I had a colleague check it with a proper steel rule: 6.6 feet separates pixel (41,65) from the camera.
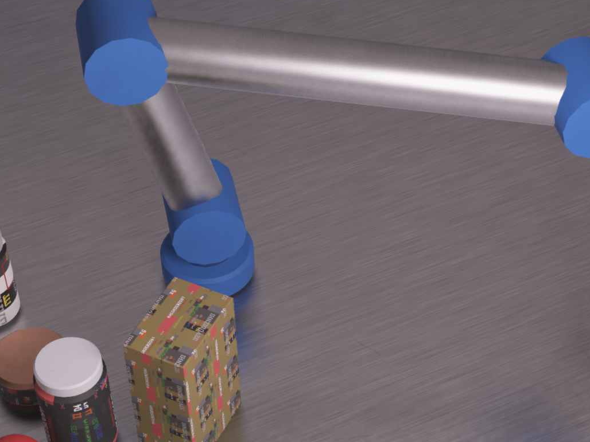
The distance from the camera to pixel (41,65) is 6.6 feet.
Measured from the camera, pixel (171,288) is 4.8 feet away.
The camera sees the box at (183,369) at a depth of 4.5 feet.
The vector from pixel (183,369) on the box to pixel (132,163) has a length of 1.8 feet.
